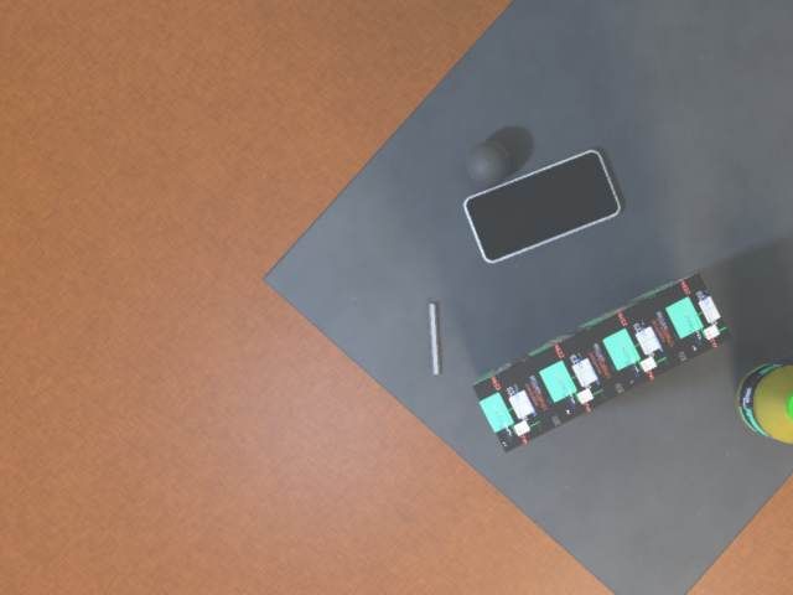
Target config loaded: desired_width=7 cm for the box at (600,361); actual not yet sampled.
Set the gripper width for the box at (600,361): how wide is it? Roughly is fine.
6 cm

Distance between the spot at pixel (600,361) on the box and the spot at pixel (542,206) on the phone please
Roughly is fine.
31 cm

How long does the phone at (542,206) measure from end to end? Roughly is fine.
14 cm

